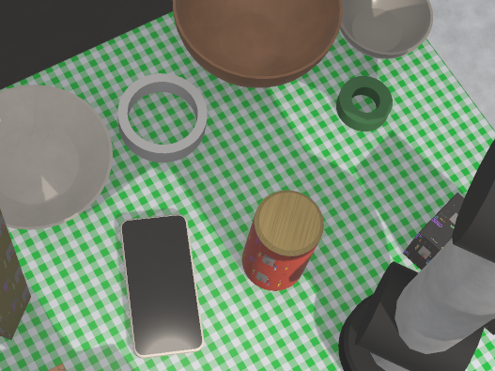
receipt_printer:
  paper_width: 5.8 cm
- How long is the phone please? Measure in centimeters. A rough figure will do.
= 15
